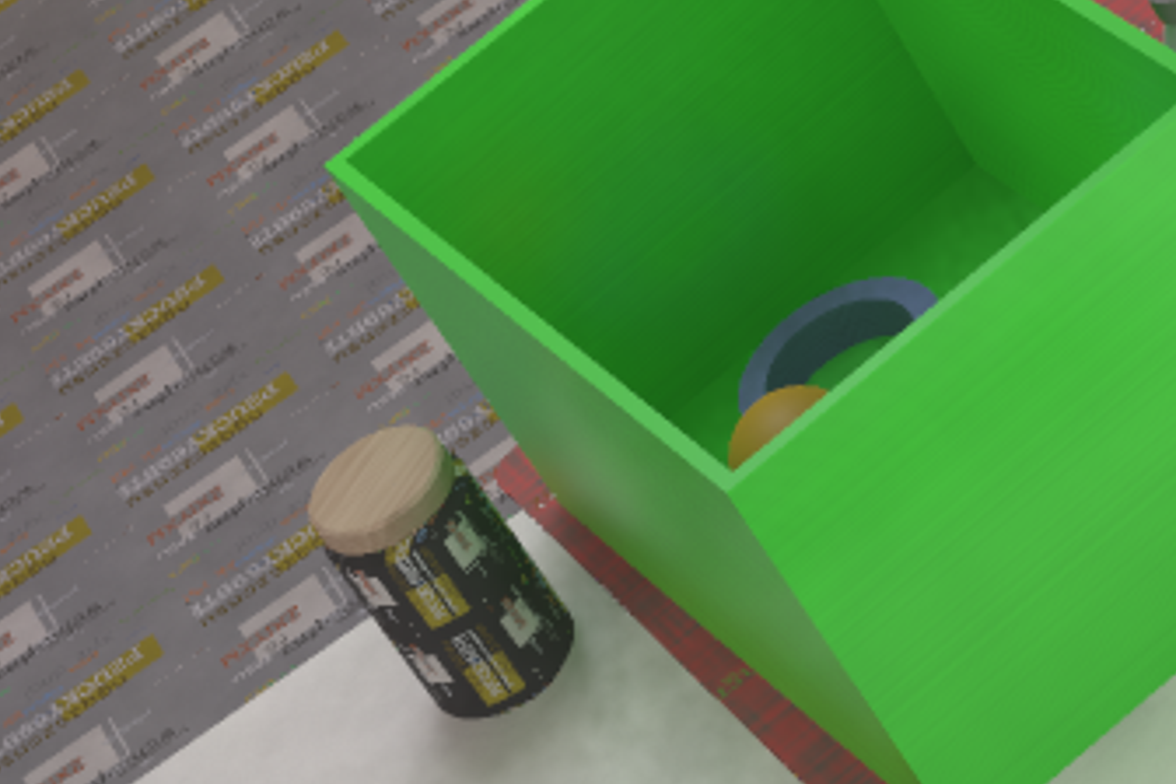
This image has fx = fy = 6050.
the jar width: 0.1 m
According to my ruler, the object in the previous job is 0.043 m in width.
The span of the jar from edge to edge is 0.1 m.
